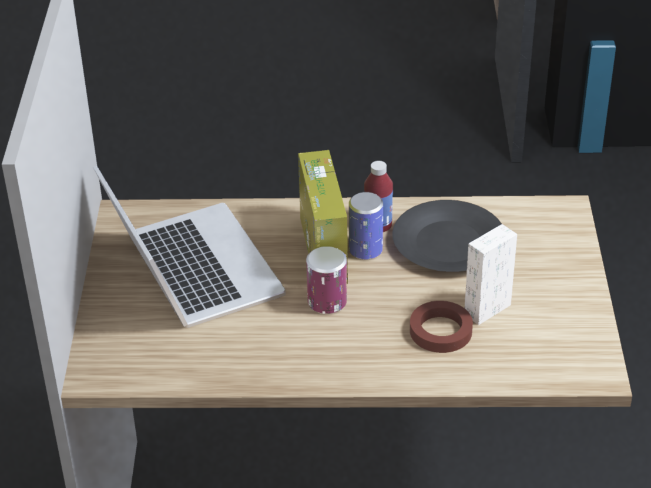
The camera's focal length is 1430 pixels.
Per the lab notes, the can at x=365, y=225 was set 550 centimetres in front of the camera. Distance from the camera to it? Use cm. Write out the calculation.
Distance from the camera: about 550.0 cm (given)
Answer: 550.0 cm
